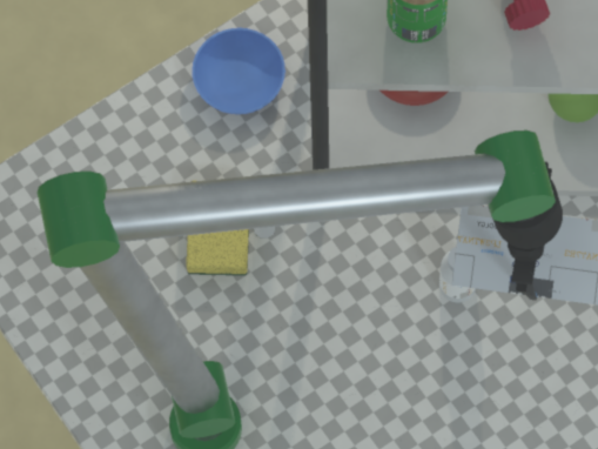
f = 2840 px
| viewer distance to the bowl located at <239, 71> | 3.5 meters |
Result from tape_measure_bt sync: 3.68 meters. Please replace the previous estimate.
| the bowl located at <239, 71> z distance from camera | 3.68 meters |
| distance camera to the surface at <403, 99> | 3.63 meters |
